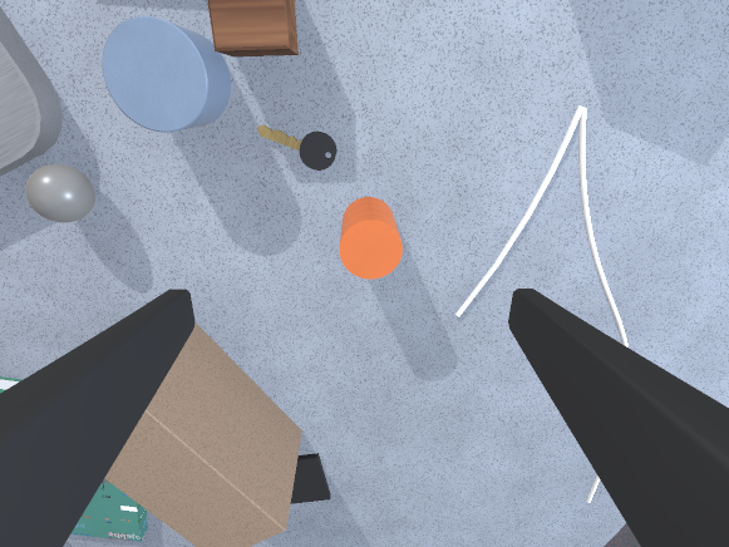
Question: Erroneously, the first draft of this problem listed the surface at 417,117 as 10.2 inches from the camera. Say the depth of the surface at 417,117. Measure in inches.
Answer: 9.5

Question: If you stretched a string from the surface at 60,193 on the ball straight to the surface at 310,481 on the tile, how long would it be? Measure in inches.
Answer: 11.7

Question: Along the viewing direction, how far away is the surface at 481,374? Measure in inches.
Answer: 12.6

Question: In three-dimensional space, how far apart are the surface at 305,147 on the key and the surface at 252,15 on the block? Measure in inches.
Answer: 2.9

